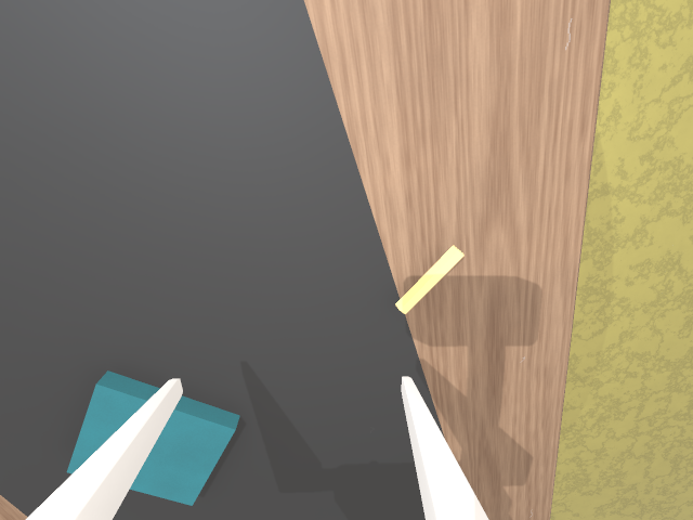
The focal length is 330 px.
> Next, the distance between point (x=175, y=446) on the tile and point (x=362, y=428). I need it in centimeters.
10
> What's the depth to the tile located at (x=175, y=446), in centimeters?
18
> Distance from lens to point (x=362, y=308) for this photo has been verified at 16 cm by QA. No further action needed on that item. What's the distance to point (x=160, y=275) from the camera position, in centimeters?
15
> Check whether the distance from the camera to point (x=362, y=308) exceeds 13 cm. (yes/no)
Yes
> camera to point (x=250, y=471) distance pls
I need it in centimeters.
20
